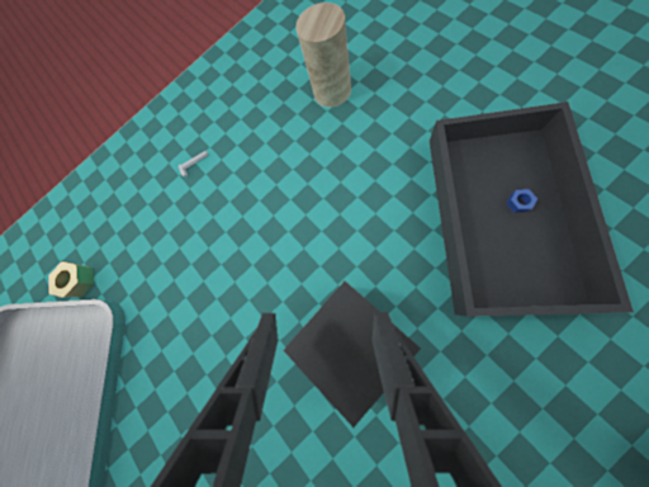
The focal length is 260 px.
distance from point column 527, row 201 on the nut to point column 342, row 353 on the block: 7.5 inches
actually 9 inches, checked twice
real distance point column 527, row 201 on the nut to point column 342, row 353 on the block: 9 inches
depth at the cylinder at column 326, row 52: 10 inches
